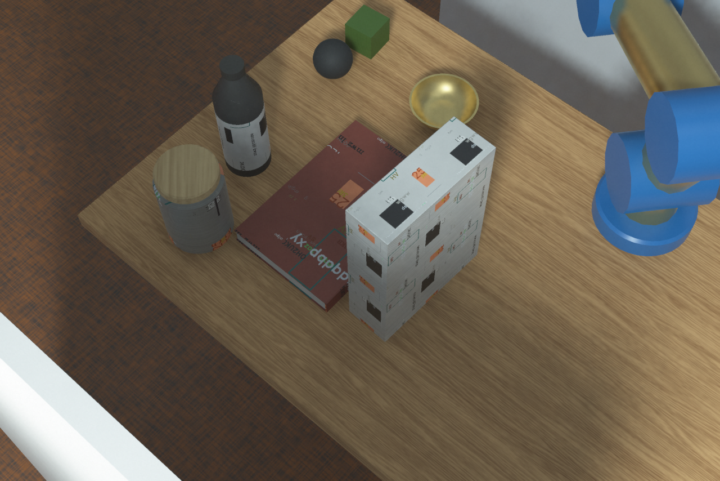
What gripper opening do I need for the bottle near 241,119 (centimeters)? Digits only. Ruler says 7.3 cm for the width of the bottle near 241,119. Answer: 7.3
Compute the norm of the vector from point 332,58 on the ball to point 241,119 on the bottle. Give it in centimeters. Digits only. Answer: 24.8
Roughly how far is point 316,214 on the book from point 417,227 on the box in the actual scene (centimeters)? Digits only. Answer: 31.4
